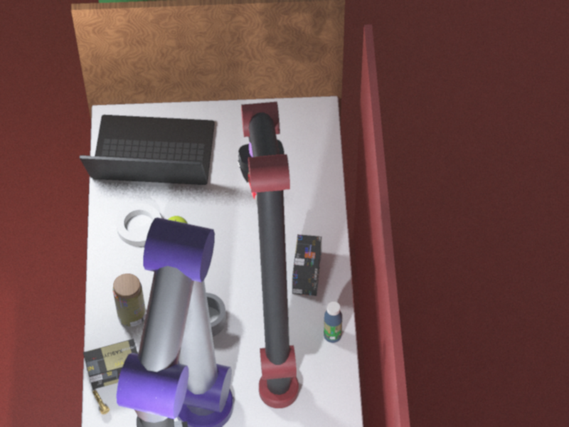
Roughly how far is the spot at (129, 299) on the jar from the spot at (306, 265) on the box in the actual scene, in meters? 0.44 m
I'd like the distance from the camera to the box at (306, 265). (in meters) 3.89 m
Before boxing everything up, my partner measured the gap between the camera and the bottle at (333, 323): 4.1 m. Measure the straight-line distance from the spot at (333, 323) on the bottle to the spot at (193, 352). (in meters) 0.51 m
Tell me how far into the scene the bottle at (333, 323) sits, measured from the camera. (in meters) 4.1 m
